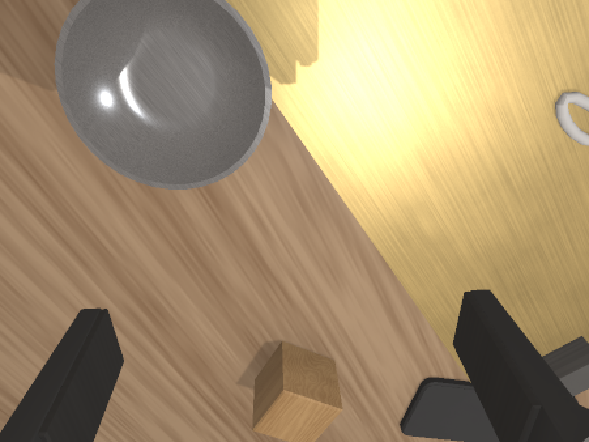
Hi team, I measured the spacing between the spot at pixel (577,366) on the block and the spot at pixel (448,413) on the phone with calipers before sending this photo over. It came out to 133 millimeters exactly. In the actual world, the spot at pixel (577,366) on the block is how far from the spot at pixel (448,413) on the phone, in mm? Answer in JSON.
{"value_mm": 133}
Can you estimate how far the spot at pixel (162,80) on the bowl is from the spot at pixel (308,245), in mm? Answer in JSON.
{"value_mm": 166}
